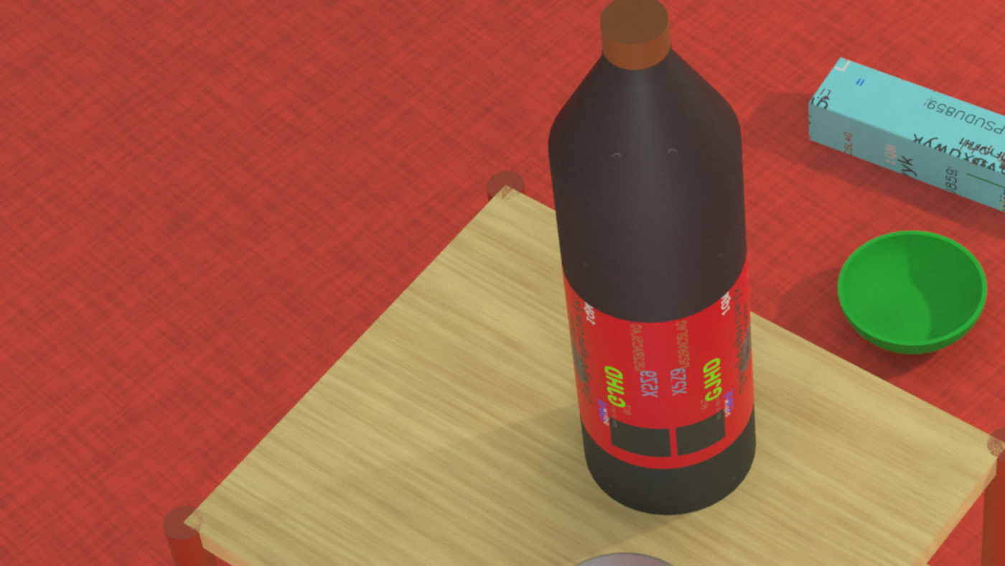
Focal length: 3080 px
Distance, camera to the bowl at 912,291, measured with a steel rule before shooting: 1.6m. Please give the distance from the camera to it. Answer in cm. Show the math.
Depth ~ 160.0 cm (your figure)
There's nothing to calculate: the depth is 160.0 cm.
